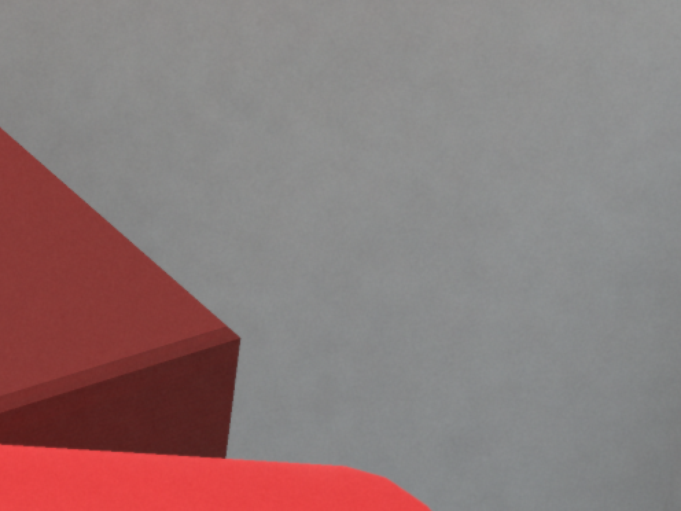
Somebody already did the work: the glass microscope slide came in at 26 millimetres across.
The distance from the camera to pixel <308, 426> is 331 millimetres.
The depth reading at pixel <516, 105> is 318 millimetres.
